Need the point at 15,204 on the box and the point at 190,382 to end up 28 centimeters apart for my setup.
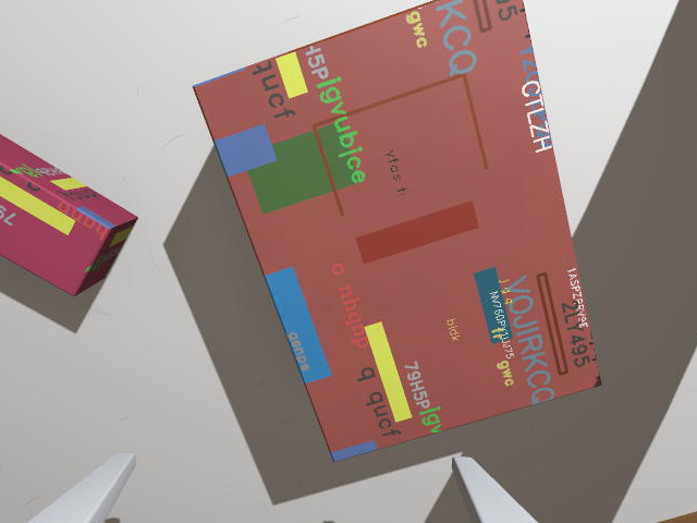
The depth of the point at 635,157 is 23 centimeters.
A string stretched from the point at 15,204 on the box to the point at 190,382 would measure 12 centimeters.
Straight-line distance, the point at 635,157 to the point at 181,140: 22 centimeters.
